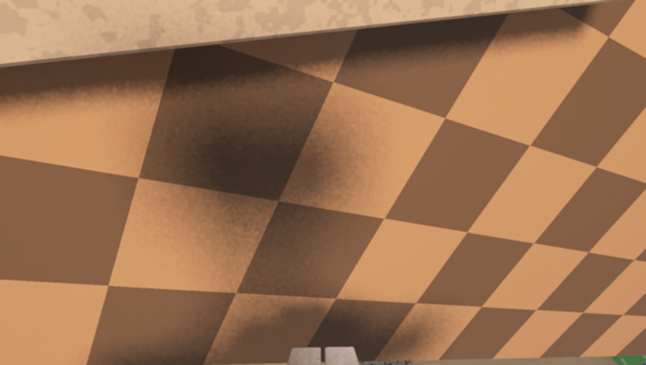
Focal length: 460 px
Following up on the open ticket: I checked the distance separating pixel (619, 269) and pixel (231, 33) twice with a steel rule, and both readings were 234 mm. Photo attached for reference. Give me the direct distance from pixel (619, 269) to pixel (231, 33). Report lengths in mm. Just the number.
234
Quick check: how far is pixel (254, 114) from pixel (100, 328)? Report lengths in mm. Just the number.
85
